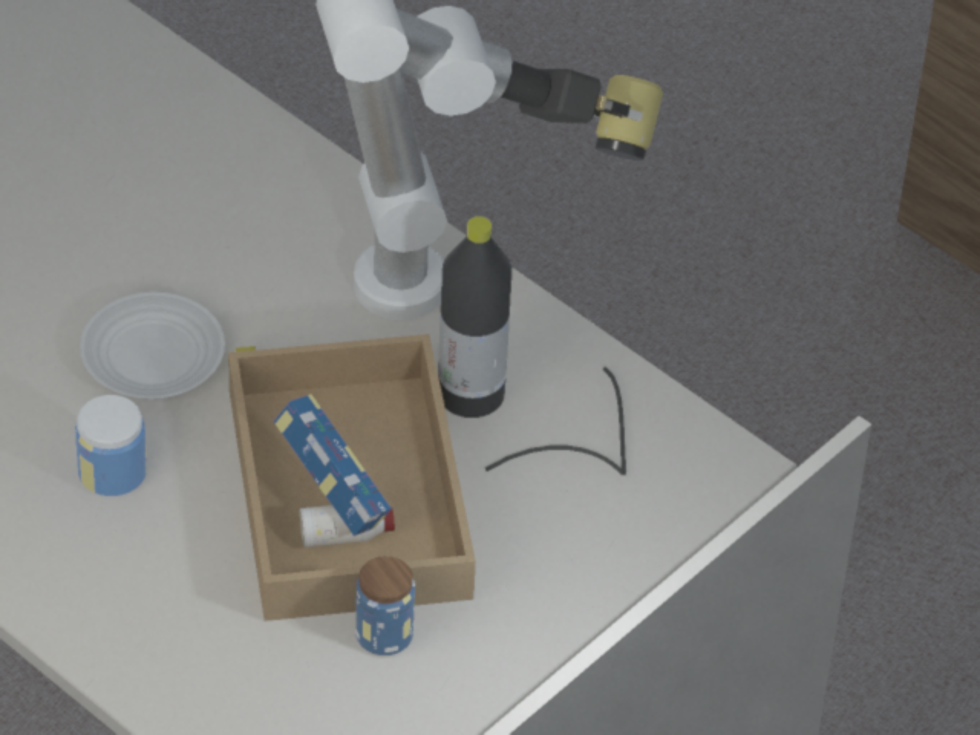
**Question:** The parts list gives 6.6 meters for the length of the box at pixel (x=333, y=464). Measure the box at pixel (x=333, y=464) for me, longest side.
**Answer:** That 6.6 meters doesn't fit this picture. I'd estimate 0.19 meters.

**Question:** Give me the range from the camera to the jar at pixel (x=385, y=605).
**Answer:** 4.42 meters

